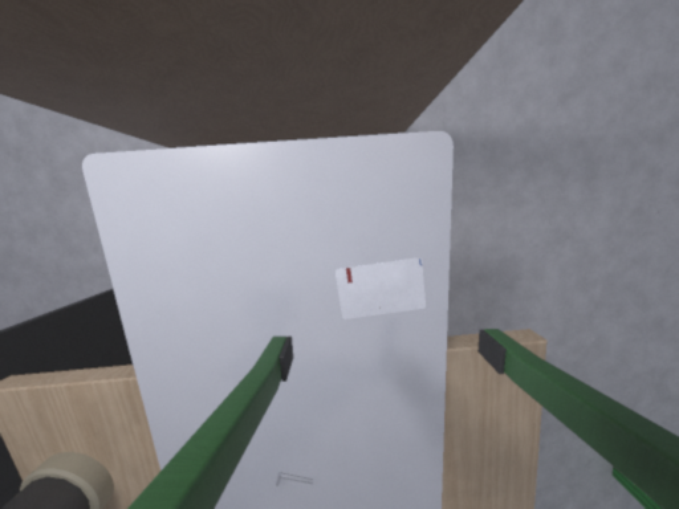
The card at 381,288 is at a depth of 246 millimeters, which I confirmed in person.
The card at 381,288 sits 246 millimeters from the camera.
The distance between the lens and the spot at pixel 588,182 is 803 millimeters.
